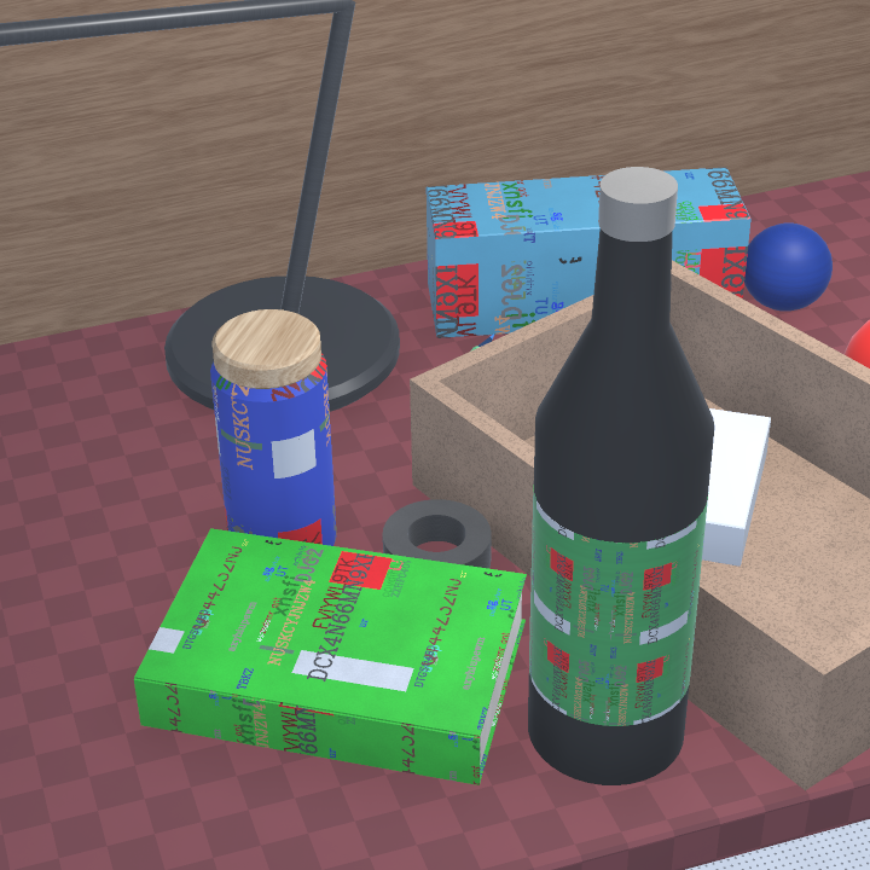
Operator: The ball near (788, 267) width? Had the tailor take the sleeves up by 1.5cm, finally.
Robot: 5.3cm
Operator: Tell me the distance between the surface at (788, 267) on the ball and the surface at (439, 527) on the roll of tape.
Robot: 31.1cm
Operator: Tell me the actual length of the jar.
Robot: 12.3cm
